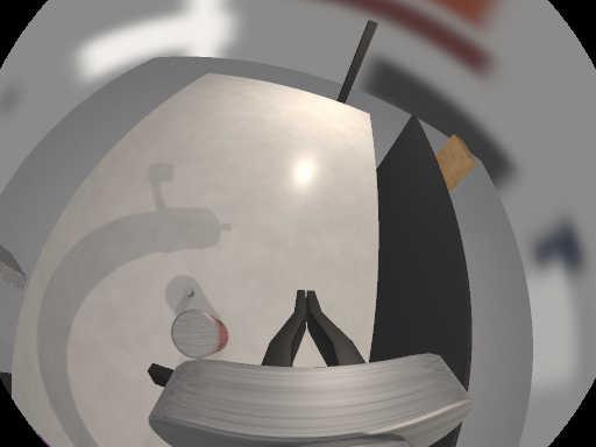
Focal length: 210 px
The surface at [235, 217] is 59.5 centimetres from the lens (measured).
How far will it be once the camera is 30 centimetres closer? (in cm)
29.5 centimetres
